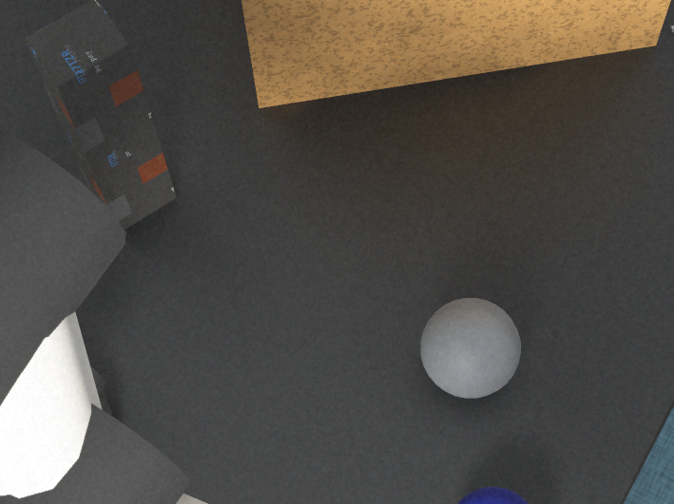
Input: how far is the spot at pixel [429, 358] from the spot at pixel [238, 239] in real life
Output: Approximately 17.5 cm.
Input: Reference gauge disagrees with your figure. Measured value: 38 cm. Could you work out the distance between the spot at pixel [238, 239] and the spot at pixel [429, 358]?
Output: It comes to 38 cm.
